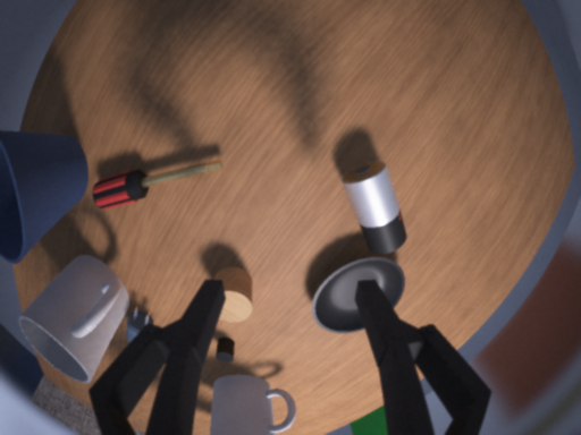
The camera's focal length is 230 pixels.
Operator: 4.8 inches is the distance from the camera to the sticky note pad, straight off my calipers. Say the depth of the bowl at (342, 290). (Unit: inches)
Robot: 7.9
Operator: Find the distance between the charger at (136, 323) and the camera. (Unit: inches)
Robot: 6.8
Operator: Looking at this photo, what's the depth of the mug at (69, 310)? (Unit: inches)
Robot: 4.2
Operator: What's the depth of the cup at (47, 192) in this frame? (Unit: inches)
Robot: 3.3
